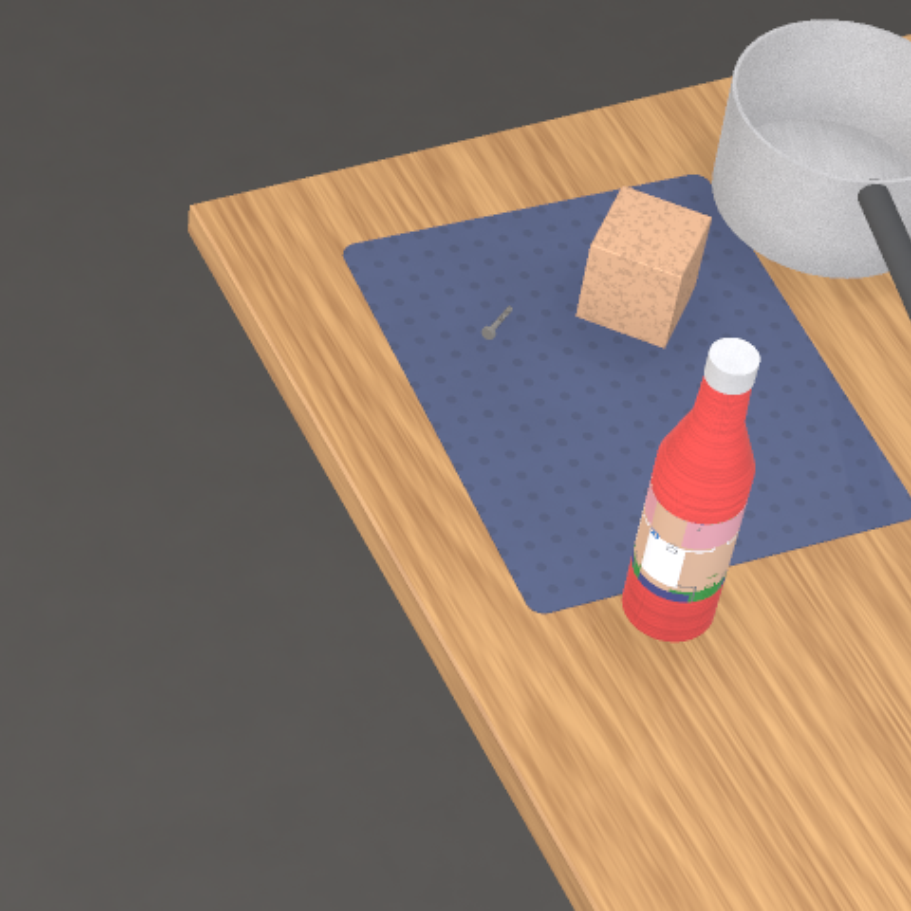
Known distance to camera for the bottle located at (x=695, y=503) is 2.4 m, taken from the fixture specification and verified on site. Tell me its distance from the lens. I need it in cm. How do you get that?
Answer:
Distance = 240.0 cm (given)
There's nothing to calculate: the depth is 240.0 cm.
